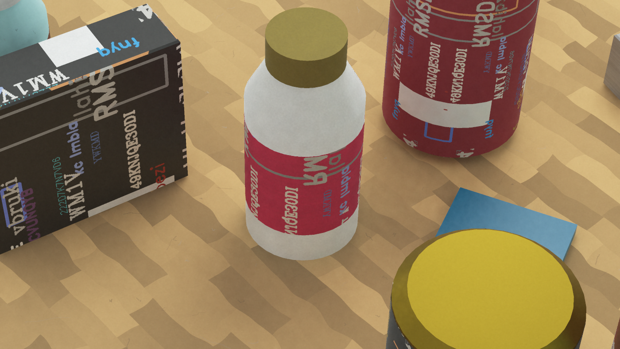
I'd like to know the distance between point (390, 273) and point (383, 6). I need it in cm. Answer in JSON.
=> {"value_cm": 16.8}
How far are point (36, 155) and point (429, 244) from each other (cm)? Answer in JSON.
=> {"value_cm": 20.2}
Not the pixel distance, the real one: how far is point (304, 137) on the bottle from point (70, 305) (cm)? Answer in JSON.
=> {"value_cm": 11.4}
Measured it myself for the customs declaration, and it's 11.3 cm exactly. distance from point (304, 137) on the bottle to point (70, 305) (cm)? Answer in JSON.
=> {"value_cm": 11.3}
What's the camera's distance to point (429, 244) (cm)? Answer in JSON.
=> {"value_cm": 39.3}
